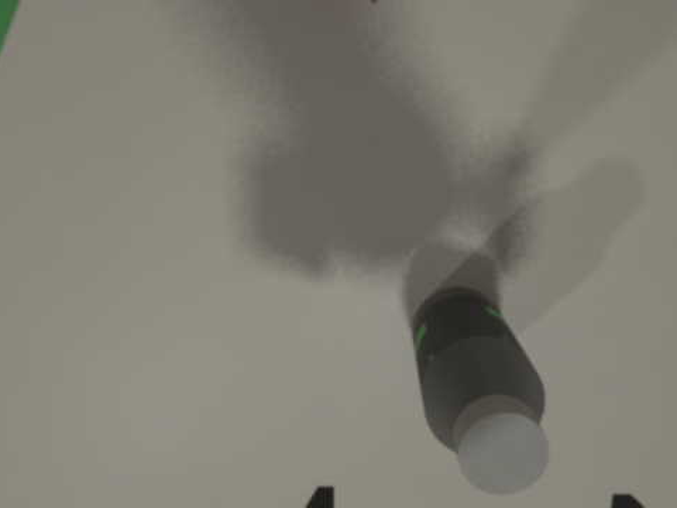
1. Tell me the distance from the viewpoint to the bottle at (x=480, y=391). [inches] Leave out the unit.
8.2
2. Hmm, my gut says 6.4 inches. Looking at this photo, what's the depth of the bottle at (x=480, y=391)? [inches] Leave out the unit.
8.2
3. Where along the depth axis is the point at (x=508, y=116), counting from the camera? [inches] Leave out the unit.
11.1
